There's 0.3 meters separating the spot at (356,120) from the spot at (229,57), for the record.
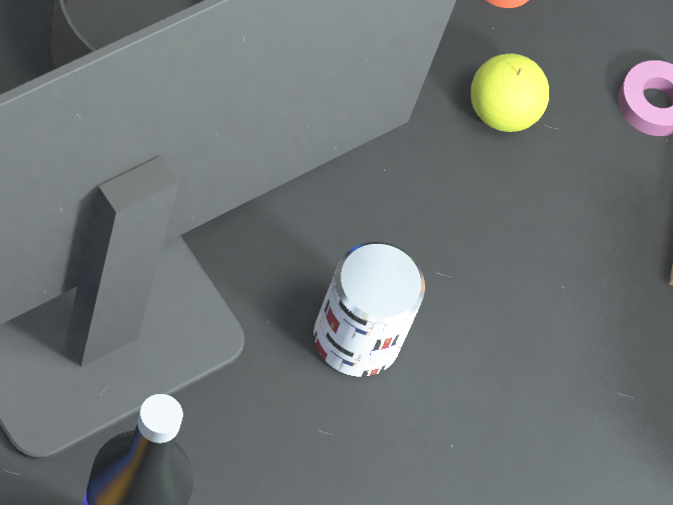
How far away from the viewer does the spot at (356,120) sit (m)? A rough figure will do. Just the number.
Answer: 2.5
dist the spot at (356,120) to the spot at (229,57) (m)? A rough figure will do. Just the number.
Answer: 0.3
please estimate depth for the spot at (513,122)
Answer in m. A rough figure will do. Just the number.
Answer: 2.7
